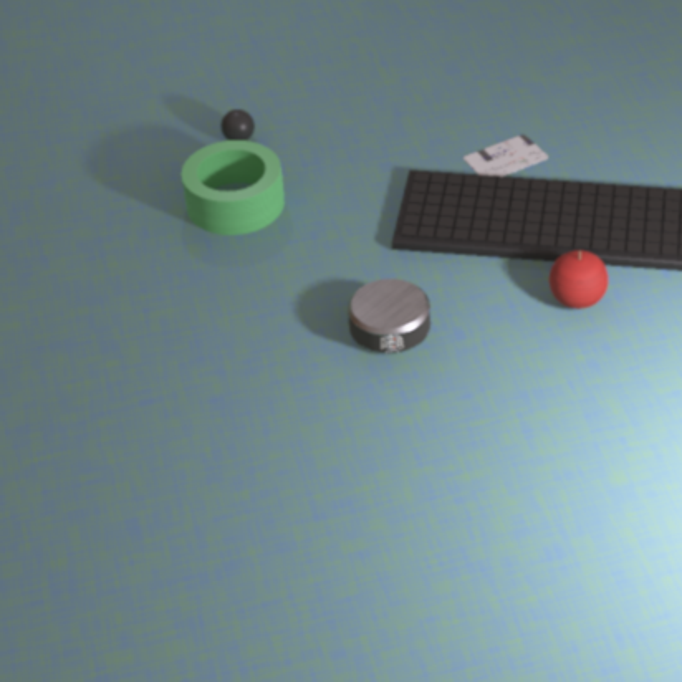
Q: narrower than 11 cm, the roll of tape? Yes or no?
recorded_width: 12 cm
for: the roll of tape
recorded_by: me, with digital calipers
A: No
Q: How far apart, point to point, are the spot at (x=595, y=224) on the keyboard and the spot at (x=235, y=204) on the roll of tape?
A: 45 cm
